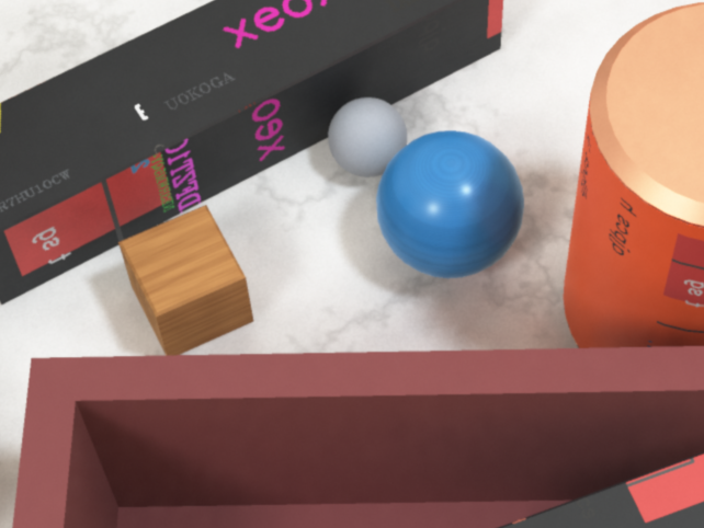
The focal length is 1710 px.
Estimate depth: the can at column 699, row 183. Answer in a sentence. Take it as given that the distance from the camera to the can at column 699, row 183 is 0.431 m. The can at column 699, row 183 is at a depth of 0.431 m.
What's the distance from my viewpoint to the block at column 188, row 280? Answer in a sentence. The block at column 188, row 280 has a depth from the camera of 0.516 m.
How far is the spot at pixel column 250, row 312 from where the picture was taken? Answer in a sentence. In camera coordinates, the spot at pixel column 250, row 312 has a depth of 0.535 m.
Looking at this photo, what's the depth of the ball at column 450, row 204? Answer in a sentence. The z-distance from the camera to the ball at column 450, row 204 is 0.51 m.
